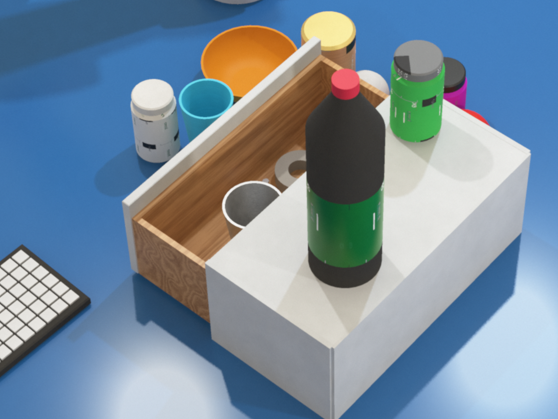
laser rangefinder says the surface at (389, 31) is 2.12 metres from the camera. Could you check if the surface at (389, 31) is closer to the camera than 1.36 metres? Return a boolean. false
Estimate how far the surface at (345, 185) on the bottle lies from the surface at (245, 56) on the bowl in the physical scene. Straight line: 0.49 metres.
